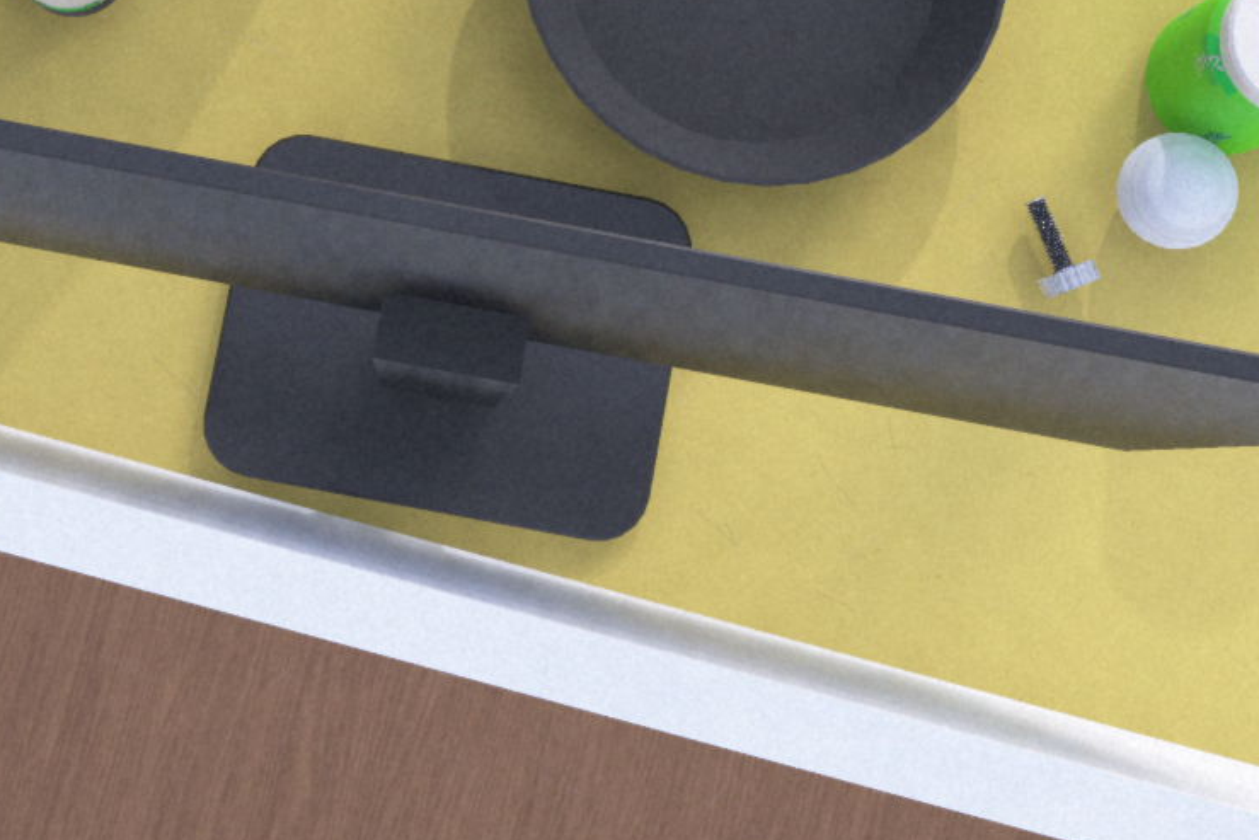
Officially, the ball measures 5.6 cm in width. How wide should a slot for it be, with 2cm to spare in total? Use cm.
That comes to 7.6cm.

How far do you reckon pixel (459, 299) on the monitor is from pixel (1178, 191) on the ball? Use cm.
Straight line: 42.6cm.

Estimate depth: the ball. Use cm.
108.8cm from the camera.

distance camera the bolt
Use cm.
The depth is 112cm.

